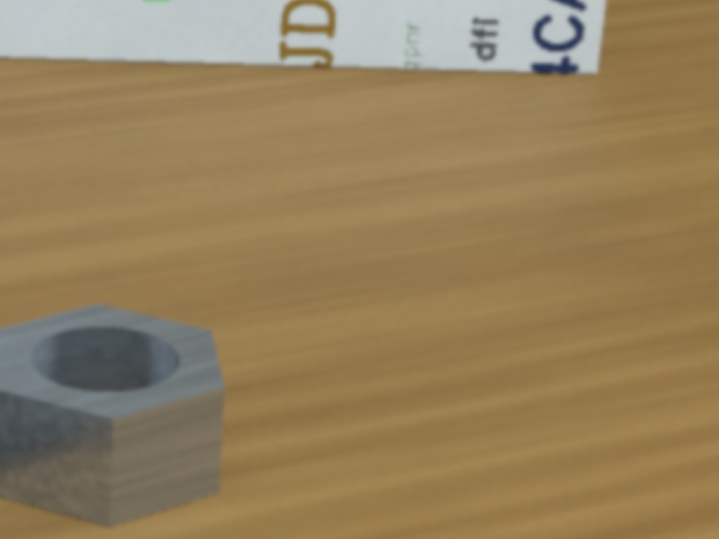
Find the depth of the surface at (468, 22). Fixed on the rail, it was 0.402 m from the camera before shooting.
0.402 m

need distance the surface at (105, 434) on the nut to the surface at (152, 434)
0.006 m

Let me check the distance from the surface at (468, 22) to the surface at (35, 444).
0.167 m

